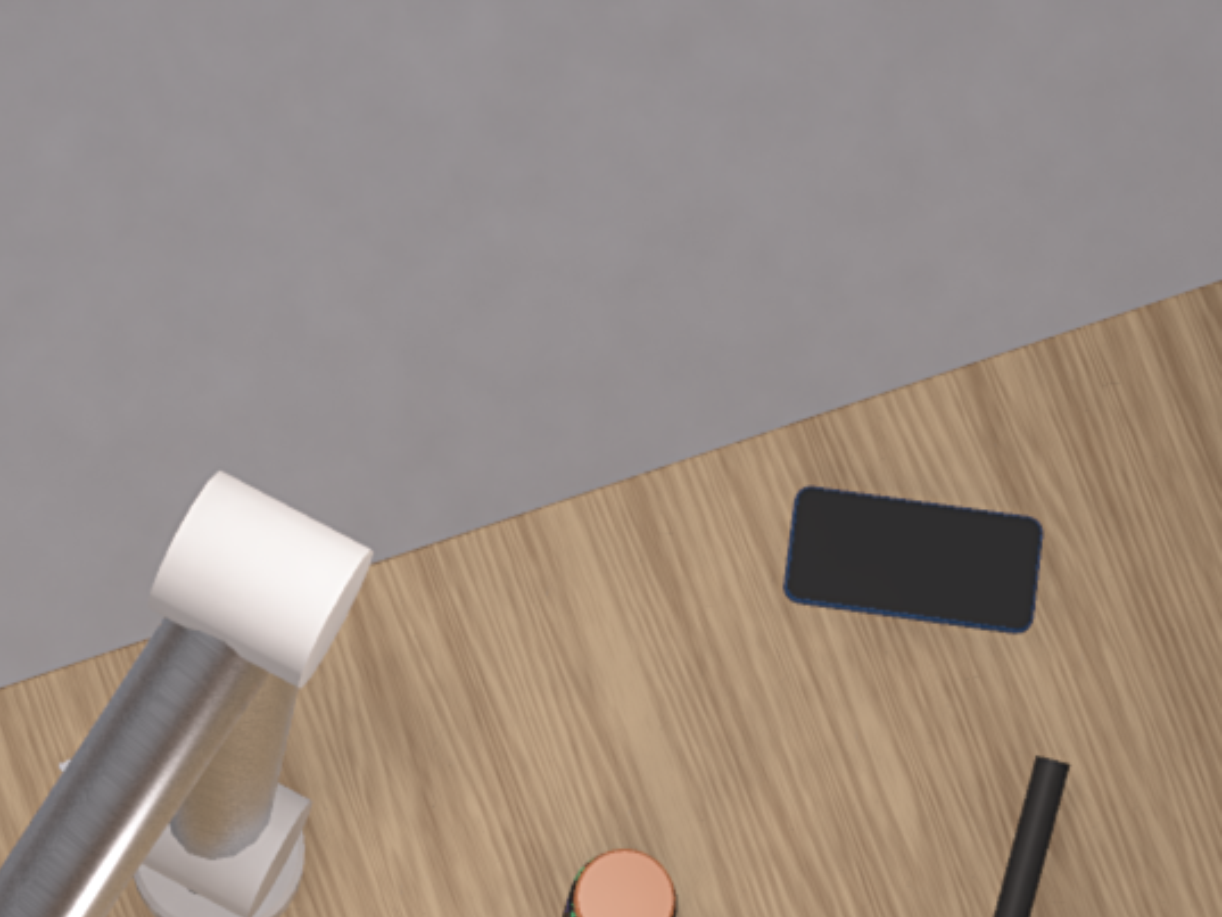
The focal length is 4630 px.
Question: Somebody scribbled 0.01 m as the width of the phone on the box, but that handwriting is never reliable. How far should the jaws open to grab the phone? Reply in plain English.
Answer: My estimate is 0.08 m.

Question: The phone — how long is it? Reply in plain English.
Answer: 0.16 m.

